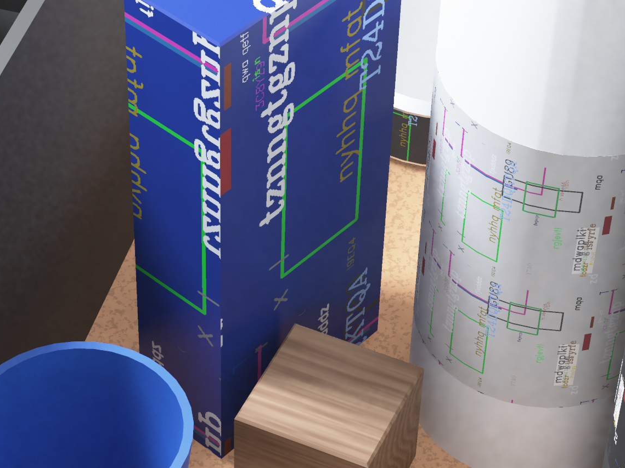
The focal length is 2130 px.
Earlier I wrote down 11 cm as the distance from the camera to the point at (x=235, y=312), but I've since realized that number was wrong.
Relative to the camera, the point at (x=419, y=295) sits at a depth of 73 cm.
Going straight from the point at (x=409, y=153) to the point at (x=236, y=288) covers 18 cm.
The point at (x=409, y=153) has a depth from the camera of 85 cm.
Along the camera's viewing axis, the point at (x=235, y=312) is 71 cm out.
